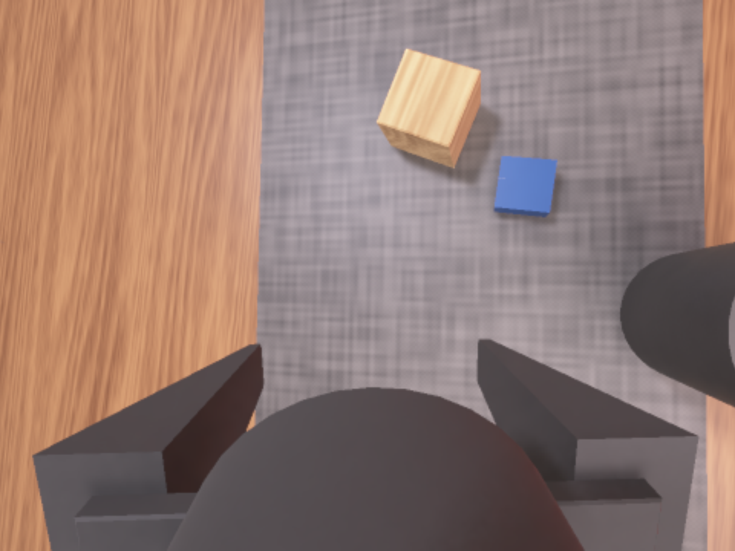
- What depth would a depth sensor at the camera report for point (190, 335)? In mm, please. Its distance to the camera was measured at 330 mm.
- 330 mm
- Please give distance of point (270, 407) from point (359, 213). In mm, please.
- 147 mm
